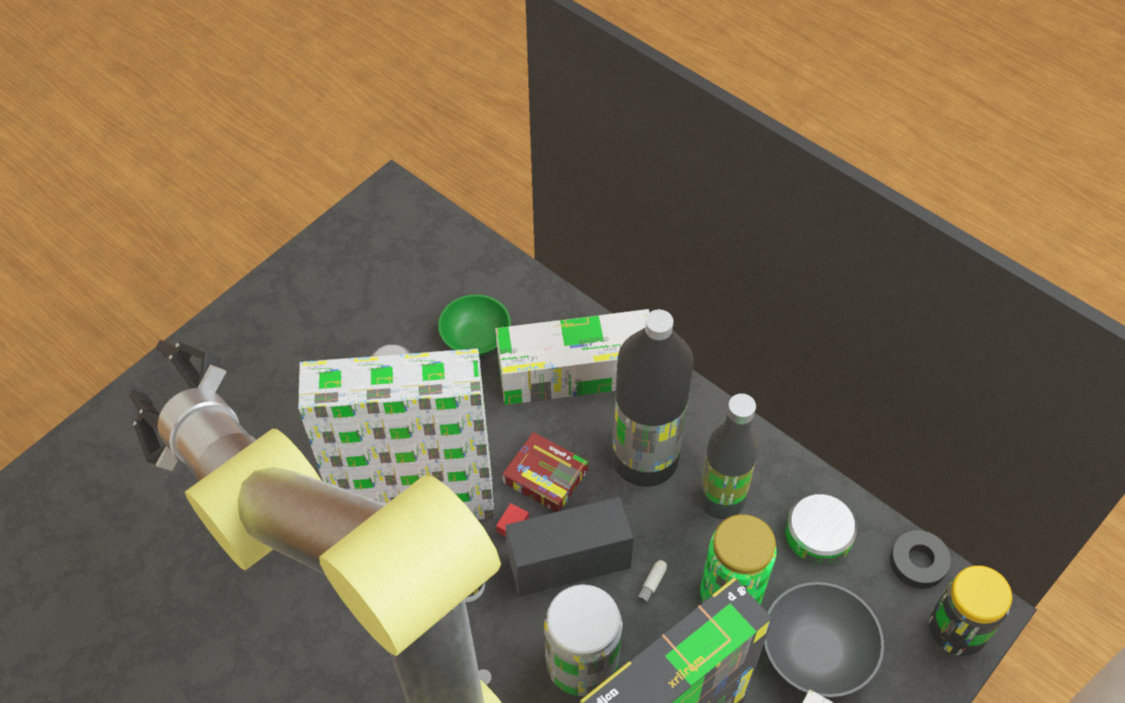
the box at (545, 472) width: 0.09 m
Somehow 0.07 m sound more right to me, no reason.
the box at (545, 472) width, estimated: 0.09 m
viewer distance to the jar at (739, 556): 1.43 m
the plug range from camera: 1.56 m
